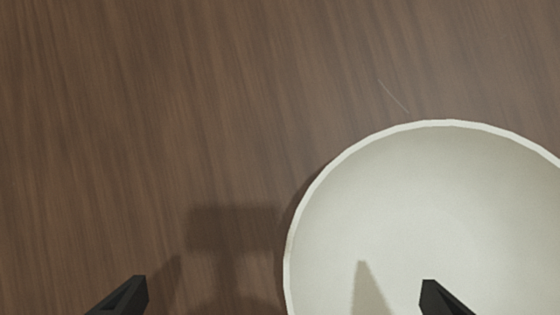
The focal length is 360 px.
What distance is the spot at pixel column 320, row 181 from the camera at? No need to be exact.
about 18 centimeters
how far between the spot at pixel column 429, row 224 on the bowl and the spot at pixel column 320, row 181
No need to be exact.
about 8 centimeters
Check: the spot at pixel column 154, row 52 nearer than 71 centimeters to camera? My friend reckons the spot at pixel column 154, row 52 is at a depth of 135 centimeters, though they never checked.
yes
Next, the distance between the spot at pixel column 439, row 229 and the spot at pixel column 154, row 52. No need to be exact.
about 22 centimeters
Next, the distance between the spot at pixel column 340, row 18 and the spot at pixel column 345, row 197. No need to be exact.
about 12 centimeters
